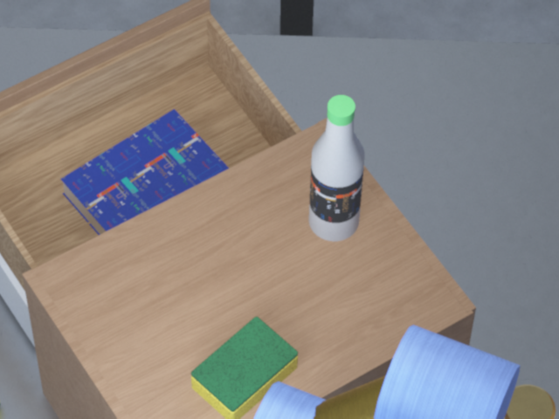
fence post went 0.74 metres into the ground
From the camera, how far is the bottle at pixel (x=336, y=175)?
approx. 2.34 metres

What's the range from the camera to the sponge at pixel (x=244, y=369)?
approx. 2.32 metres

